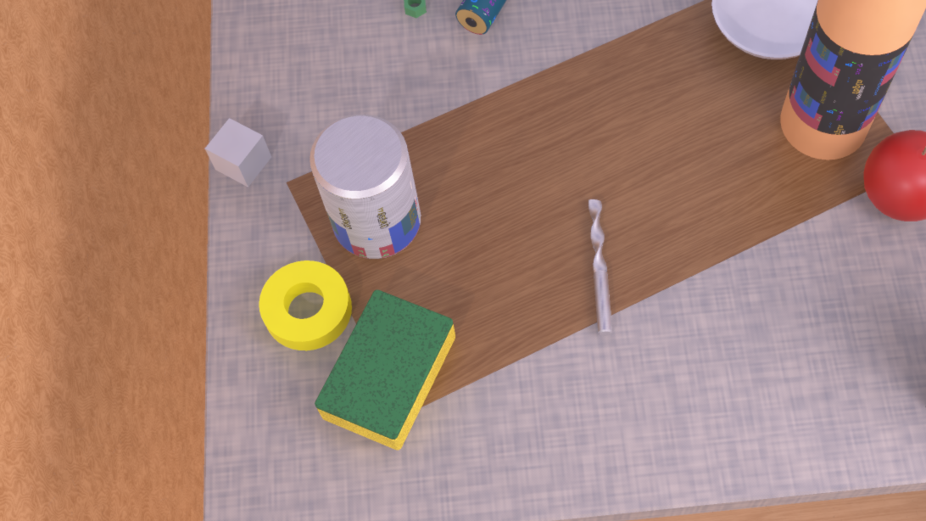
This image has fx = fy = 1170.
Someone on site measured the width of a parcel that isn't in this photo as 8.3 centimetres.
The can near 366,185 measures 7 centimetres across.
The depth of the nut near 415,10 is 105.9 centimetres.
